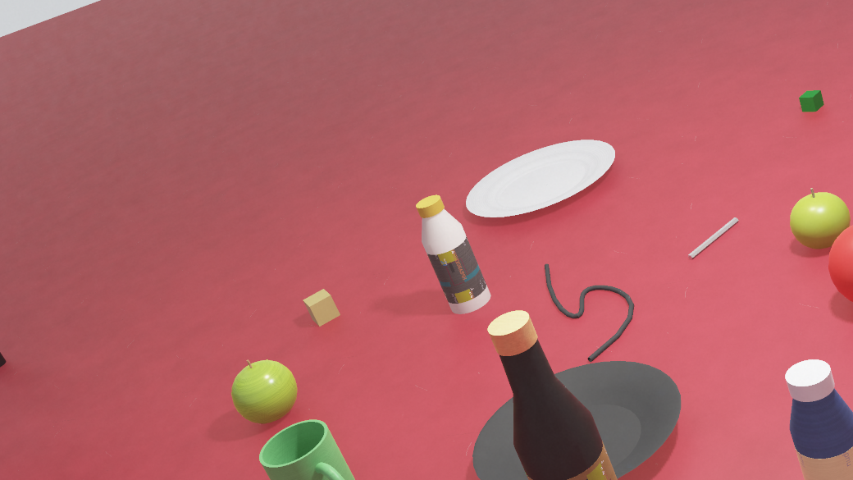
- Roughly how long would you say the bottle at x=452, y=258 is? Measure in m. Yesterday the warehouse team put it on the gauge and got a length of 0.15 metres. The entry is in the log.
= 0.15
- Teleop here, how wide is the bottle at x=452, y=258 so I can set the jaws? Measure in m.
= 0.05
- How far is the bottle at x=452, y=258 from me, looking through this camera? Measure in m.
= 1.34
